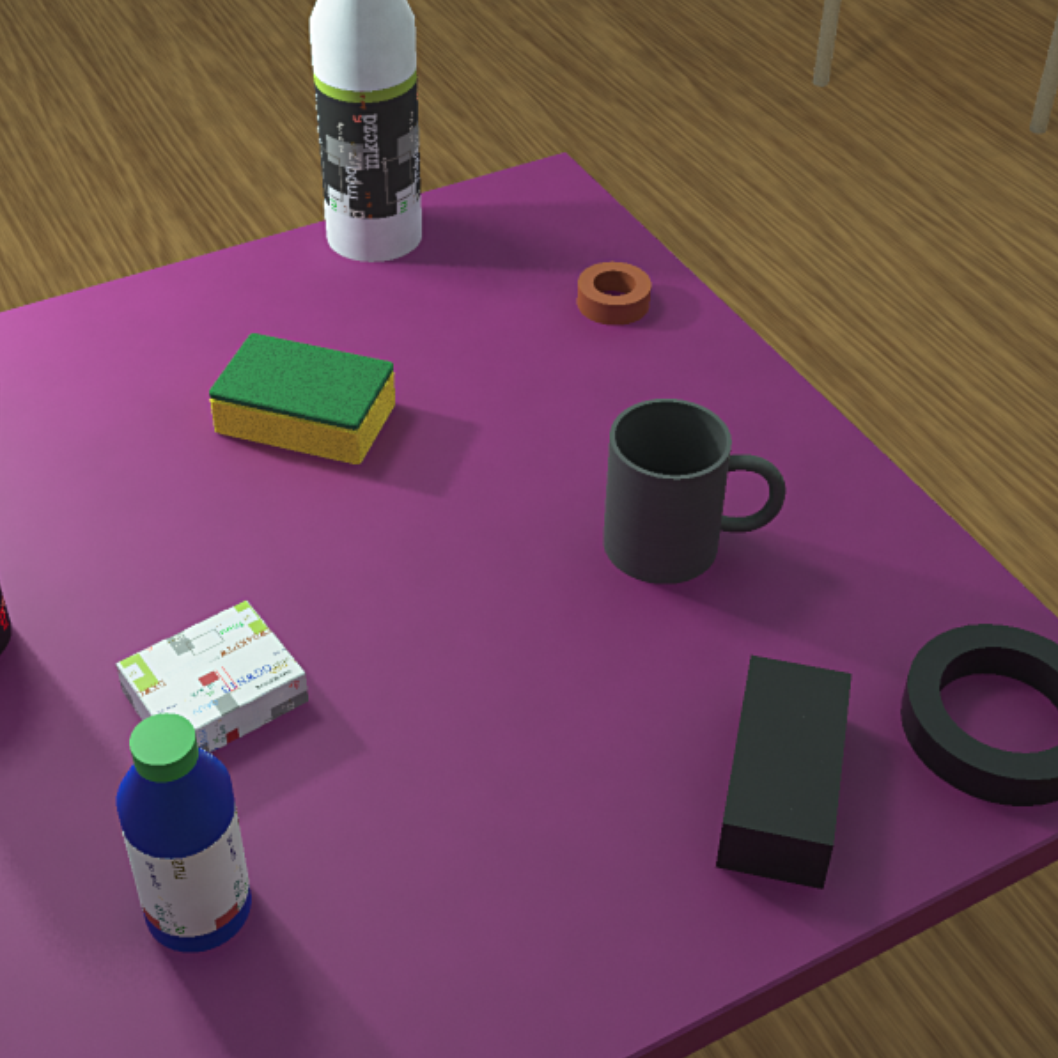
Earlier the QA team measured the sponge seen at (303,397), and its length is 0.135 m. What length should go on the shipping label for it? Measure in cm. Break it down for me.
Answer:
True size = 13.5 cm (your figure)
Answer: 13.5 cm
